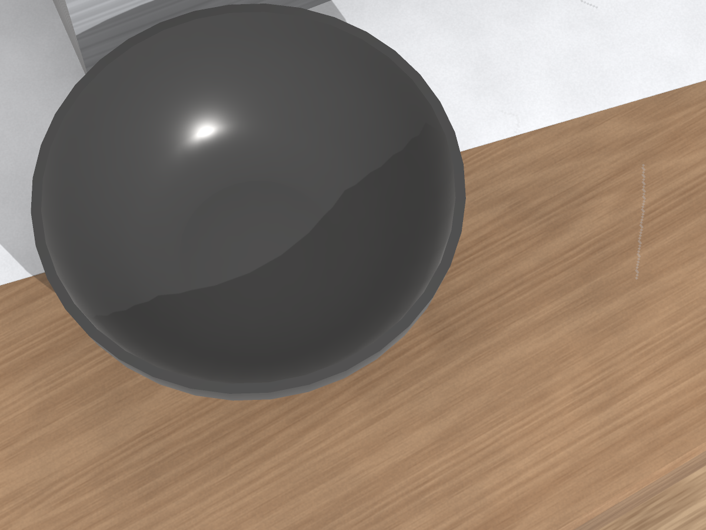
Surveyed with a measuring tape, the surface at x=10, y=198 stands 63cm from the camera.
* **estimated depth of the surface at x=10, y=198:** 63cm.
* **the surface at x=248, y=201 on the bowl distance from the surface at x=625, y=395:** 16cm.
